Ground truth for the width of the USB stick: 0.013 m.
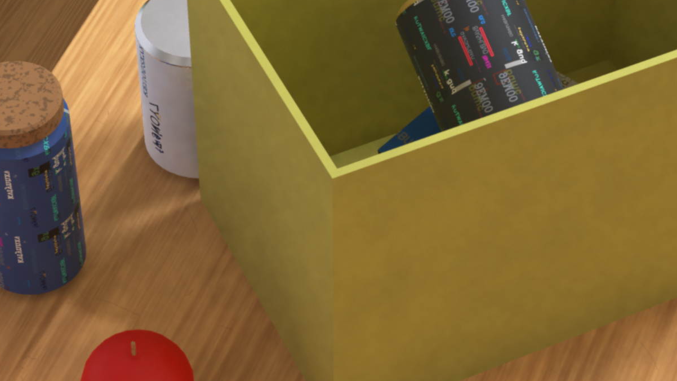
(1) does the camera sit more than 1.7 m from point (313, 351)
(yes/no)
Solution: no
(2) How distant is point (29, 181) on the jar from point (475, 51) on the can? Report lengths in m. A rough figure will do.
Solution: 0.3 m
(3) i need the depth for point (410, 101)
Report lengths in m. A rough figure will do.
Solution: 1.5 m
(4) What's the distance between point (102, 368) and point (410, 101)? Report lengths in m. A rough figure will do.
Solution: 0.3 m
